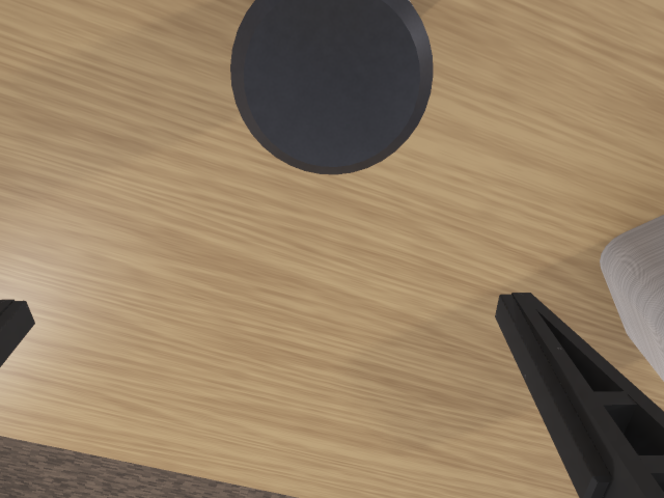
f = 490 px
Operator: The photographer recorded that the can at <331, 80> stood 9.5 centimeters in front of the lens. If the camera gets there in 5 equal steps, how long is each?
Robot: That comes to 1.9 centimeters.
